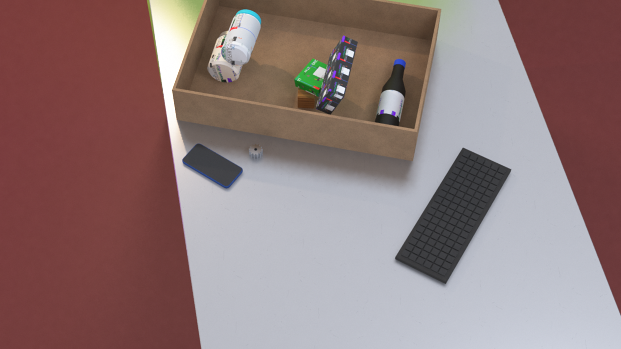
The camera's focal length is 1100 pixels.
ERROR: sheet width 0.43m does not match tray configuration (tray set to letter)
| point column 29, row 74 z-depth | 3.89m. |
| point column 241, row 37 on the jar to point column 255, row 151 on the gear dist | 0.29m. |
